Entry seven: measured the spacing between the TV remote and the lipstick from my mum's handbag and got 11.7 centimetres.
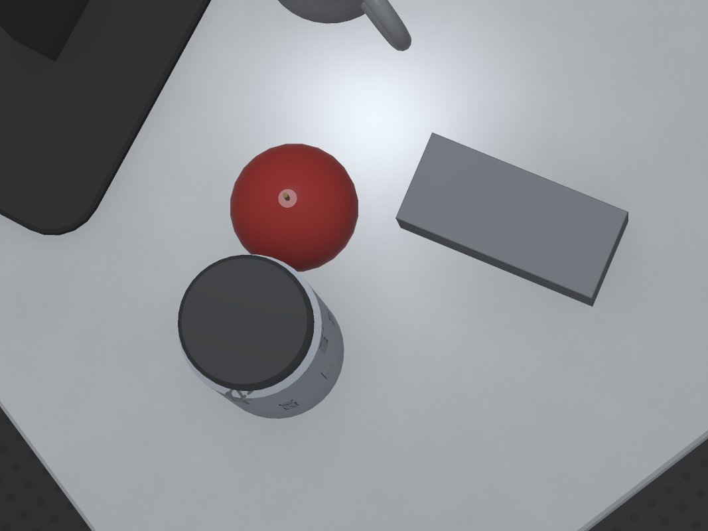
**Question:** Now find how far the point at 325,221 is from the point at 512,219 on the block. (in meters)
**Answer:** 0.09 m

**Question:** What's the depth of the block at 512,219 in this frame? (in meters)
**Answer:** 1.48 m

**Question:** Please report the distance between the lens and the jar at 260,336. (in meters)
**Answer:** 1.38 m

